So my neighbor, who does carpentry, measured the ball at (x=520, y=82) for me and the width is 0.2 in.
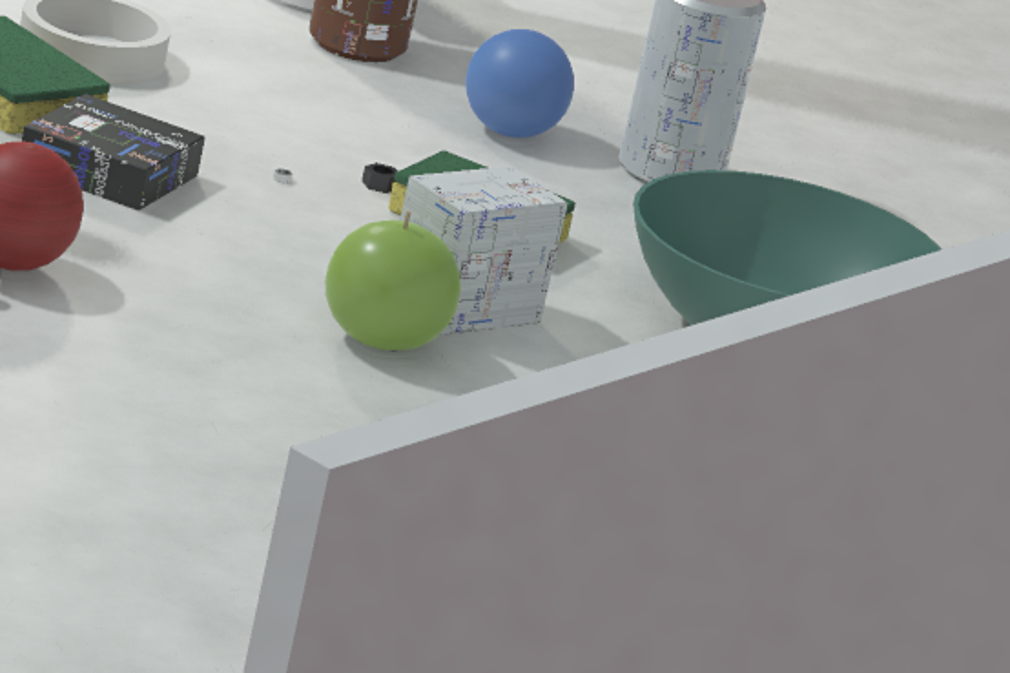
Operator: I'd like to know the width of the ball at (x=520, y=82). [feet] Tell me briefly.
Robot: It looks closer to 0.2 ft, so I'd double-check that 0.2 in.
